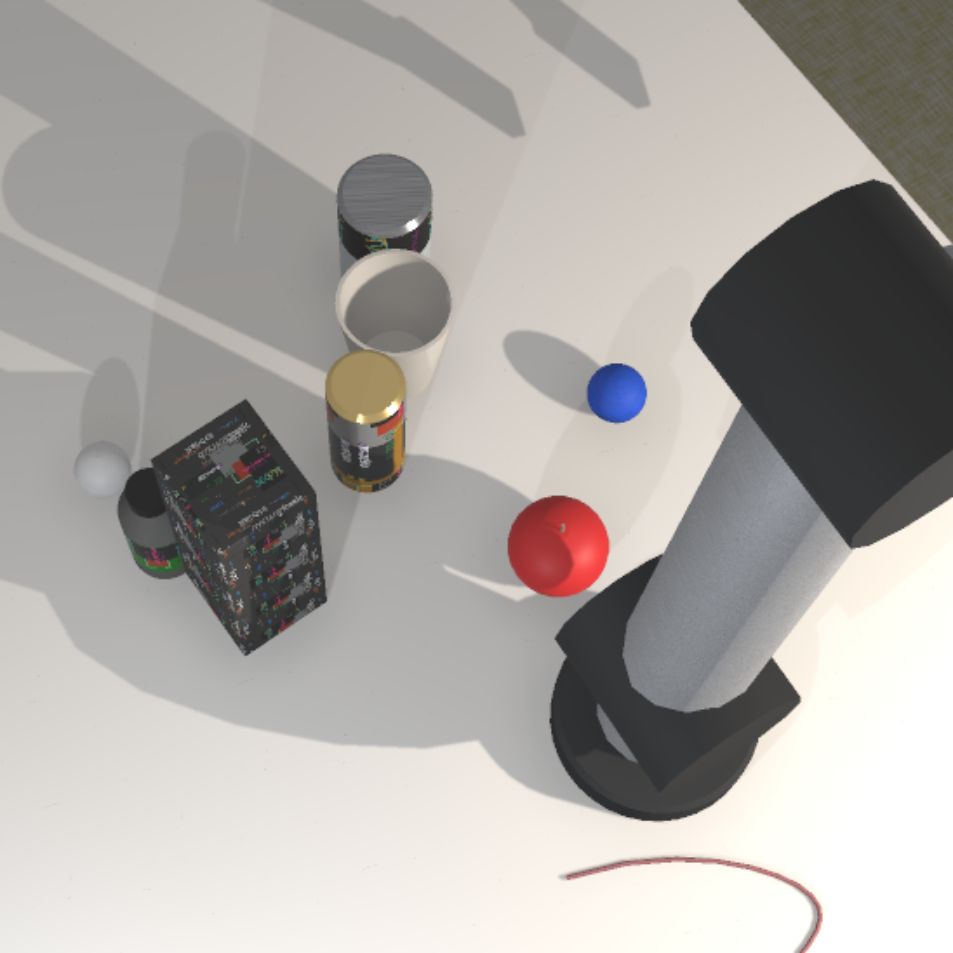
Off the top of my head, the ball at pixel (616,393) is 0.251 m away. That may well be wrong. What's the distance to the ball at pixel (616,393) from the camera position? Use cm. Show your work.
Physical size ≈ 4.2 cm
Edge pixels: (586, 393), (646, 393)
Apparent size = 646 − 586 = 60 px
Focal length ≈ 1910 px
Distance = focal length × physical size ÷ apparent size = 1910 × 4.2 ÷ 60 = 133.7 cm
